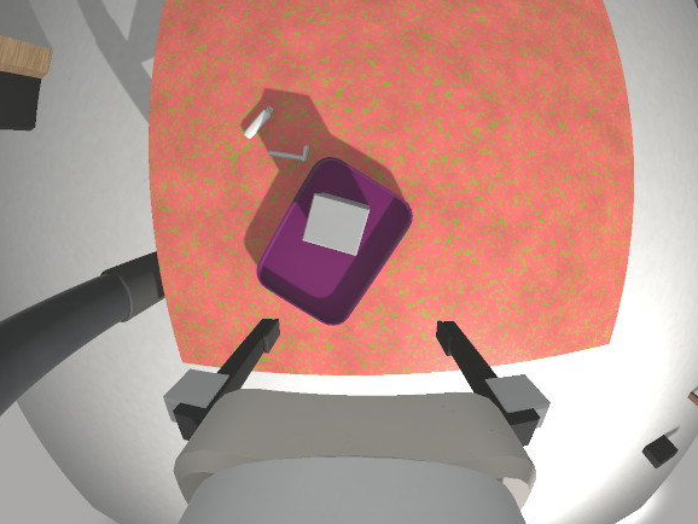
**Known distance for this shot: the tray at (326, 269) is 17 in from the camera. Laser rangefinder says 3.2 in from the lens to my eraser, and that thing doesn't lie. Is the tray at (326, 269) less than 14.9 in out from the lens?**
Nope

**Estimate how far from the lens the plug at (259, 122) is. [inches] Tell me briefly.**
Depth: 14.9 in.

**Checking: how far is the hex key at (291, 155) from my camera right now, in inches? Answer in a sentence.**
The depth is 15.4 in.

